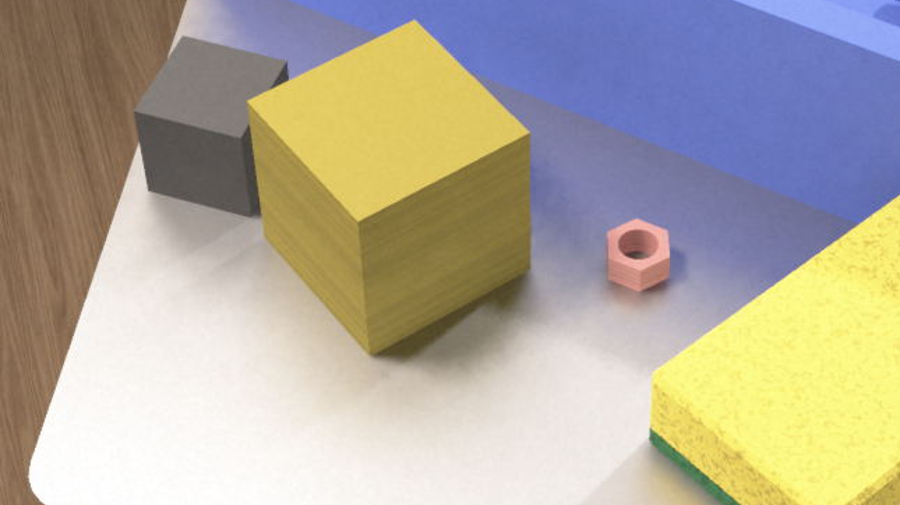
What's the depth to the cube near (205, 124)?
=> 766 millimeters
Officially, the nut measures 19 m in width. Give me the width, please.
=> That 19 m doesn't fit this picture. I'd estimate 19 millimeters.
